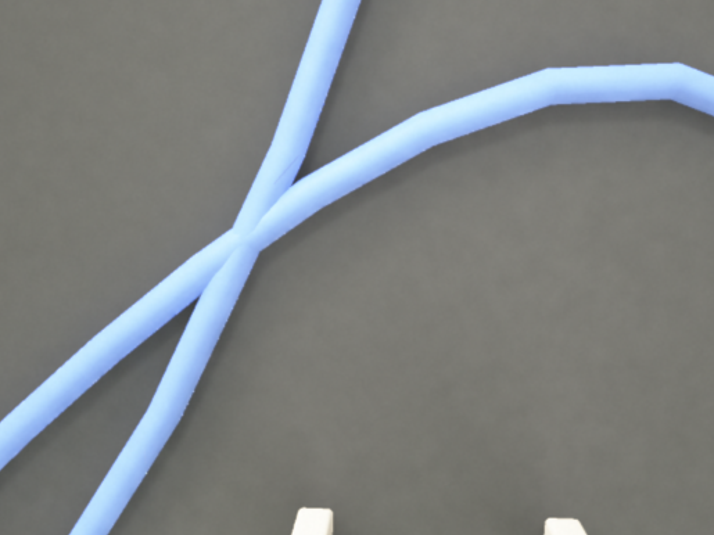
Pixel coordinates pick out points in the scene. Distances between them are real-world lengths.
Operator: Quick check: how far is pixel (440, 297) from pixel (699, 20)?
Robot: Straight line: 6.3 centimeters.
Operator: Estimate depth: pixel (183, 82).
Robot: The camera is 10 centimeters from pixel (183, 82).
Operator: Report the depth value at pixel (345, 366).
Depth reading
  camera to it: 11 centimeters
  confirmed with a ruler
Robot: 11 centimeters.
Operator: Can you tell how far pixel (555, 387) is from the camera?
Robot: 11 centimeters from the camera.
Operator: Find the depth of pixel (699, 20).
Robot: Depth: 10.2 centimeters.
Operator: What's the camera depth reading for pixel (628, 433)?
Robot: It's 11.1 centimeters away.
